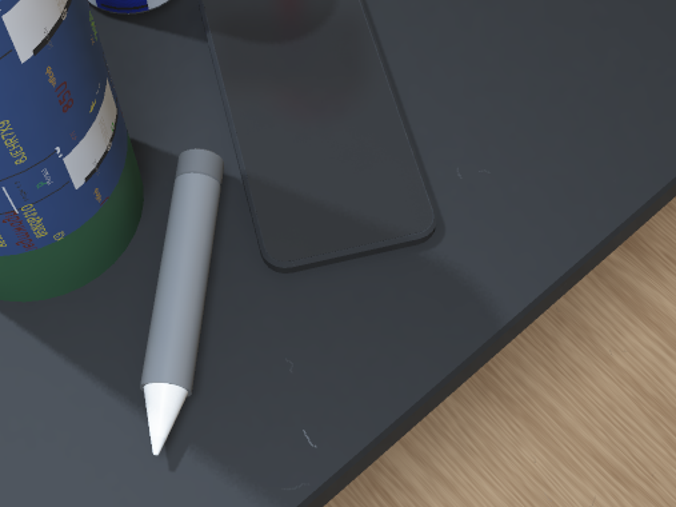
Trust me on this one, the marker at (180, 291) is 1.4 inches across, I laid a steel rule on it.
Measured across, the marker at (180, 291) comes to 1.4 inches.
